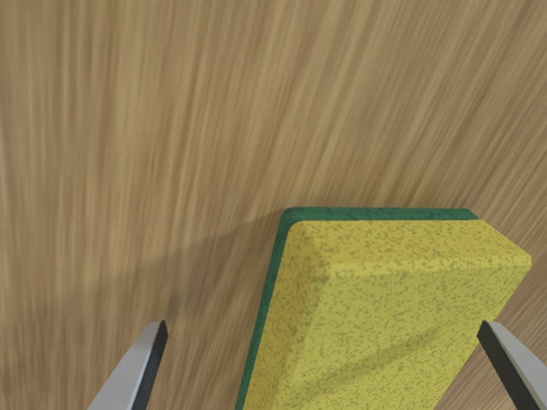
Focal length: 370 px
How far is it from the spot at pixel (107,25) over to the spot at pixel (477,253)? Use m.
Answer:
0.101
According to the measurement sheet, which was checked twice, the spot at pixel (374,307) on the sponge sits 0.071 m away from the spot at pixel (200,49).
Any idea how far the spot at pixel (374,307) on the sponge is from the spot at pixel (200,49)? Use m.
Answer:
0.071
